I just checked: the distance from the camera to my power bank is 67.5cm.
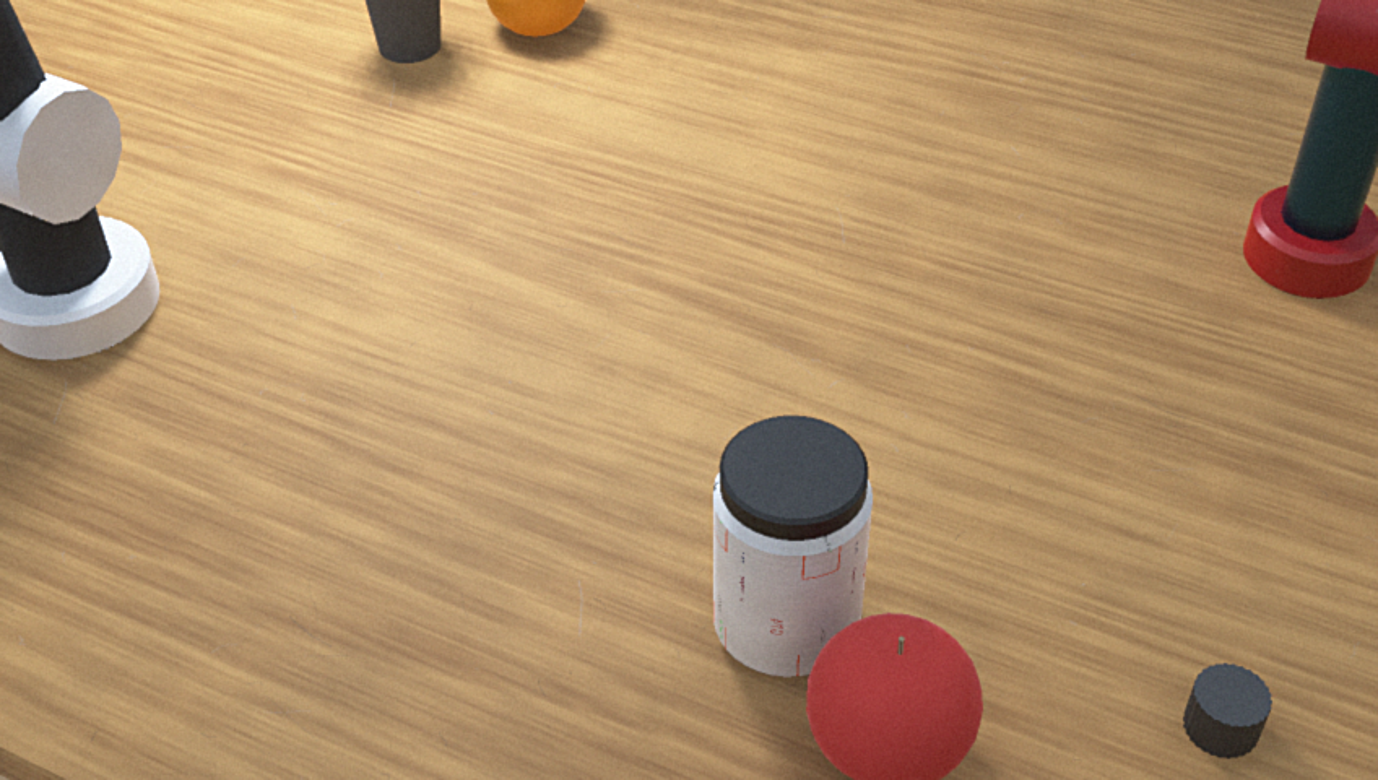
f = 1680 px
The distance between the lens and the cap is 77.8cm.
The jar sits 75.6cm from the camera.
